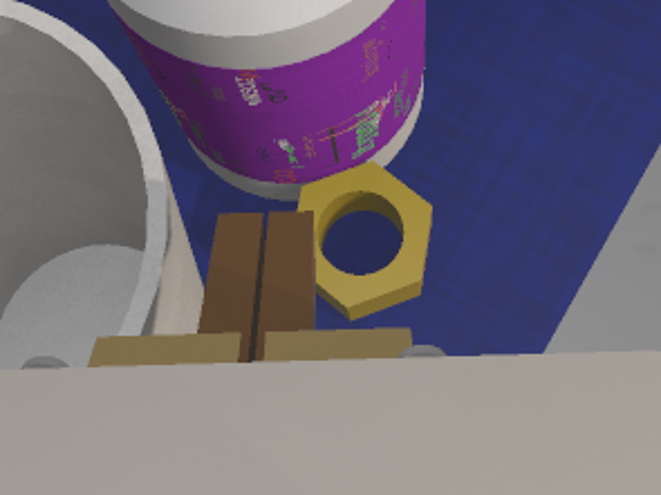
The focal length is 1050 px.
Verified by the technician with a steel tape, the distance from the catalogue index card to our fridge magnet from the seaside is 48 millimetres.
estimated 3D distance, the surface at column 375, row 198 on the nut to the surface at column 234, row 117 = 54 millimetres
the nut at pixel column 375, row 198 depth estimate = 259 millimetres
